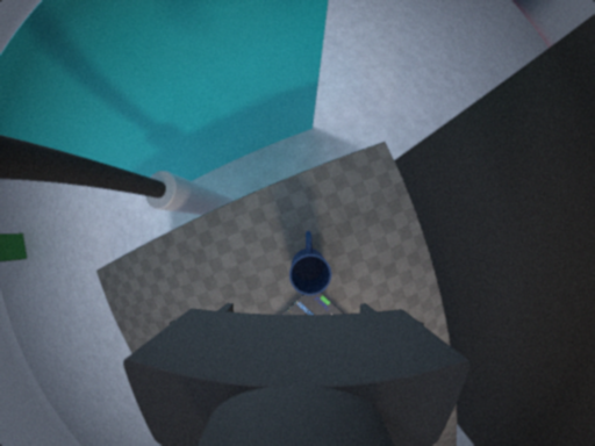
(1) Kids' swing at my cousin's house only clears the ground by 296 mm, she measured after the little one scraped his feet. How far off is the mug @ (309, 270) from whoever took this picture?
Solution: about 459 mm
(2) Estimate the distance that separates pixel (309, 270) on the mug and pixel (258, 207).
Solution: about 165 mm
